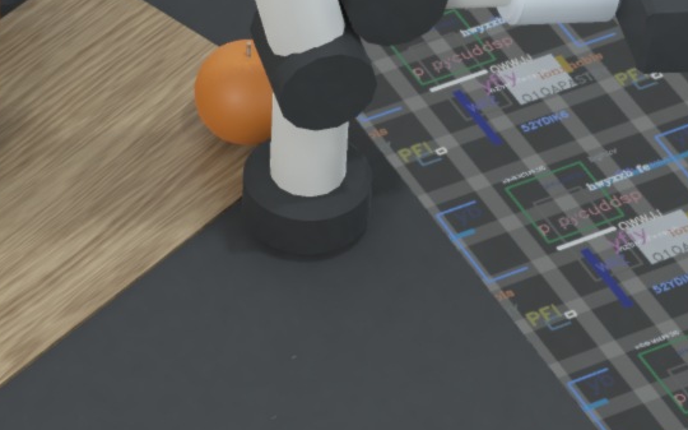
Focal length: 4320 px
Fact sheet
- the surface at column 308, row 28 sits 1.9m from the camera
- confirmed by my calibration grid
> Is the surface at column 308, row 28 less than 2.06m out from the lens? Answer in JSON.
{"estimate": true}
